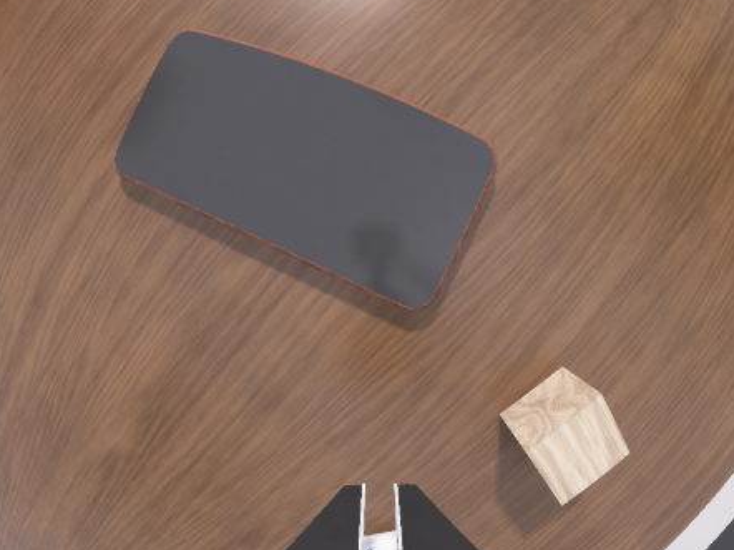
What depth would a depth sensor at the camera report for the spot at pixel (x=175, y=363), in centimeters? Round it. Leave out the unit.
16
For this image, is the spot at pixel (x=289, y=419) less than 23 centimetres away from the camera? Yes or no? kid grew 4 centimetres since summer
Yes.
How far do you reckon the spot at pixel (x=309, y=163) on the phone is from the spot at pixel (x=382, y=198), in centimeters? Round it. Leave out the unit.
3
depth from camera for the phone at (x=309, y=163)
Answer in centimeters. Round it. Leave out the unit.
15
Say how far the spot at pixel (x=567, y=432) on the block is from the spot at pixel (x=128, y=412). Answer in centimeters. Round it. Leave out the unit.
20
